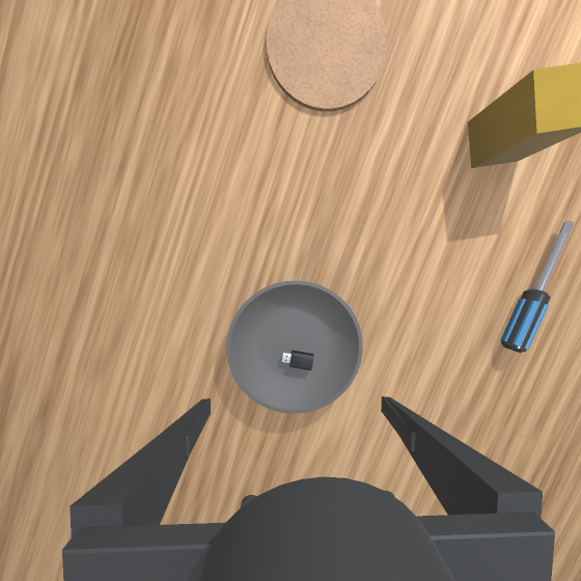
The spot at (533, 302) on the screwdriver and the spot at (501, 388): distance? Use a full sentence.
Measured in 3D, the distance from the spot at (533, 302) on the screwdriver to the spot at (501, 388) is 8.3 centimetres.
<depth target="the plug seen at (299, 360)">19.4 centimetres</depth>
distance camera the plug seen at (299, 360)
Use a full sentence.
The distance between the lens and the plug seen at (299, 360) is 19.4 centimetres.
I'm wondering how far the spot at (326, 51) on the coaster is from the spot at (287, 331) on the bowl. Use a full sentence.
As the crow flies, the spot at (287, 331) on the bowl to the spot at (326, 51) on the coaster is 22 centimetres.
